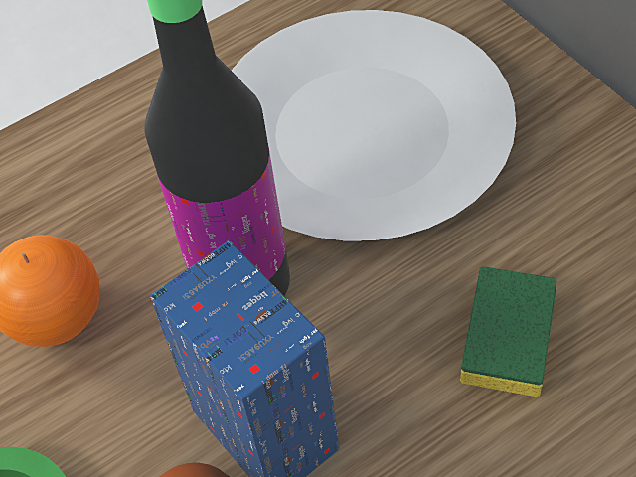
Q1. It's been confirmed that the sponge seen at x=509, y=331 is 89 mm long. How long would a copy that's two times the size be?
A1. 178 mm

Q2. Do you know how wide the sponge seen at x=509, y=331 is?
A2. ~56 mm

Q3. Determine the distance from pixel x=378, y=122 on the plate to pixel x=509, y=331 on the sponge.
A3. ~238 mm

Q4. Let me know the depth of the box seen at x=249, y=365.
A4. ~592 mm

